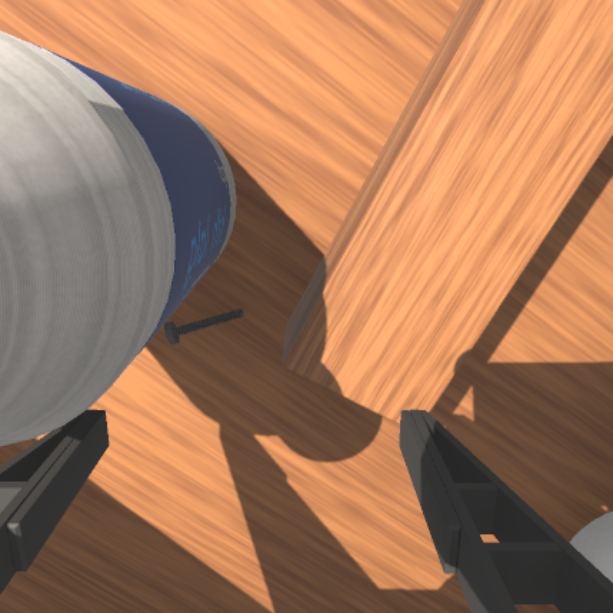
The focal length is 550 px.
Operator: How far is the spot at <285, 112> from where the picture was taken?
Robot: 159 mm.
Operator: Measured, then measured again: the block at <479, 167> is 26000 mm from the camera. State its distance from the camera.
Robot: Roughly 128 mm. The 26000 mm figure must have the wrong number or unit.
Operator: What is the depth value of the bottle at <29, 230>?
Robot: 56 mm.
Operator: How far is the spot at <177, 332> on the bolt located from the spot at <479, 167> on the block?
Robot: 98 mm.
